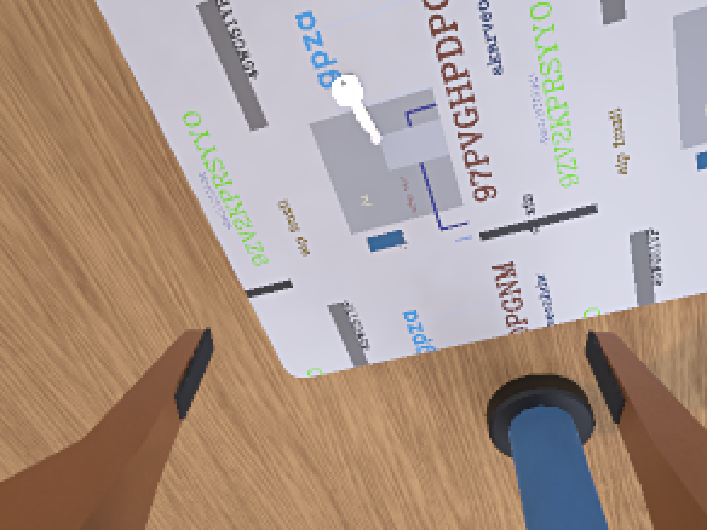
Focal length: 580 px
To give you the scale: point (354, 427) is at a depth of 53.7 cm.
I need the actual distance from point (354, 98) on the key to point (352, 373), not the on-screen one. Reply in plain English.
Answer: Straight line: 24 cm.
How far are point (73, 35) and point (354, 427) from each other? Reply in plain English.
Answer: I get 38.1 cm.
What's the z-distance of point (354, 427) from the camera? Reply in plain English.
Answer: From what you told me, 53.7 cm.
